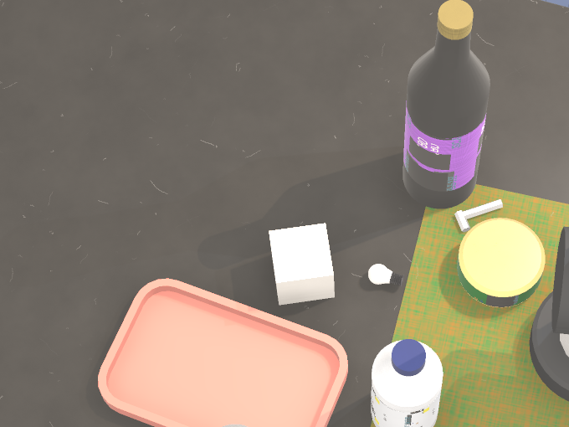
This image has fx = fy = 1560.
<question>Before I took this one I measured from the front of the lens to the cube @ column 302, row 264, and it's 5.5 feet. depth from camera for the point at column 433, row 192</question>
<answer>Depth: 5.7 feet.</answer>
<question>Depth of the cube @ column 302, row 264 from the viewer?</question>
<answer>The answer is 5.5 feet.</answer>
